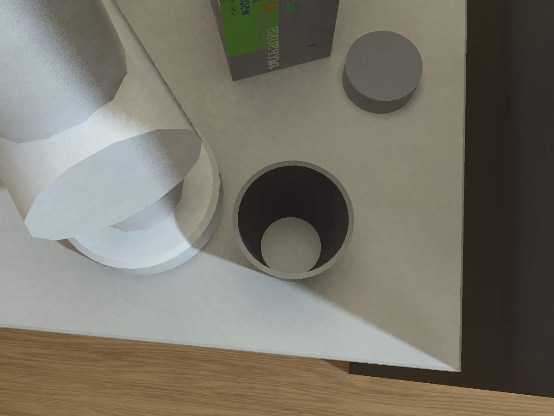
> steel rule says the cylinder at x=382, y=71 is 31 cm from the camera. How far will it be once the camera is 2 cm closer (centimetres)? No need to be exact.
29 cm
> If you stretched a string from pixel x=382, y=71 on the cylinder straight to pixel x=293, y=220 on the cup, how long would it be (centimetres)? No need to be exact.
about 9 cm
